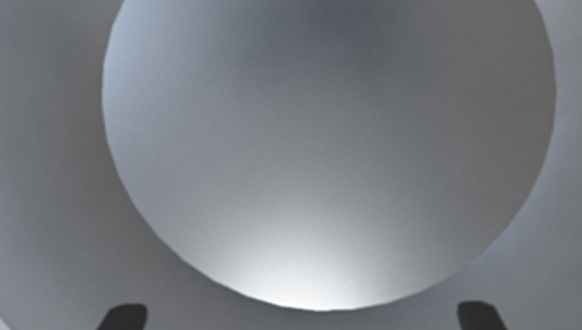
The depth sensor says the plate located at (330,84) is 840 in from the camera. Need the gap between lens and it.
That 840 in doesn't fit this picture. I'd estimate 6.6 in.
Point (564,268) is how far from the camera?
7 in
